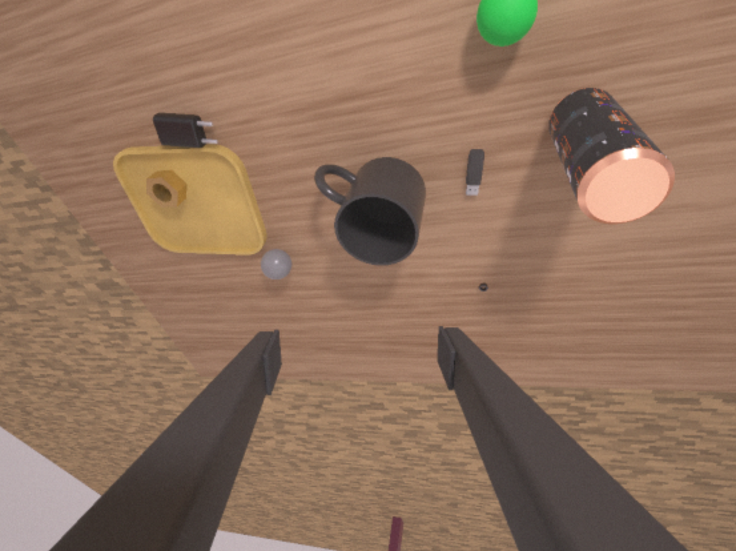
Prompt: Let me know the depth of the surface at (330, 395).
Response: 222.4 cm

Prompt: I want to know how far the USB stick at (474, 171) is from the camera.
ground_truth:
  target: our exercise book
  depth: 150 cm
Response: 38.5 cm

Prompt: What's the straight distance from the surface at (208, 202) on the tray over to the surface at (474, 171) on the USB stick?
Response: 32 cm

